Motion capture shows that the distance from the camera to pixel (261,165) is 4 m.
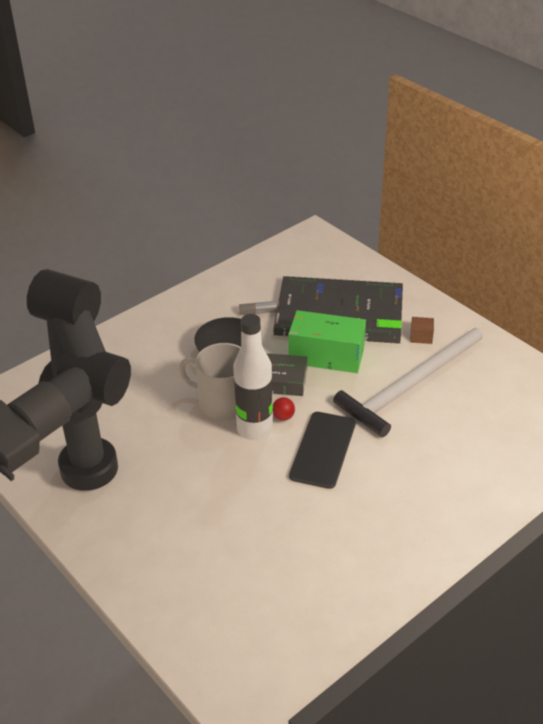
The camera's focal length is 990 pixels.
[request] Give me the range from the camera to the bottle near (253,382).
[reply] The camera is 1.57 m from the bottle near (253,382).
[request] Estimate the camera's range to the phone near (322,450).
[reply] It's 1.63 m away.
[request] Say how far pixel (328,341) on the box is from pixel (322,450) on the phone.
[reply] Straight line: 0.21 m.
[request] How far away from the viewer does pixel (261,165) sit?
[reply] That's given as 4 m.
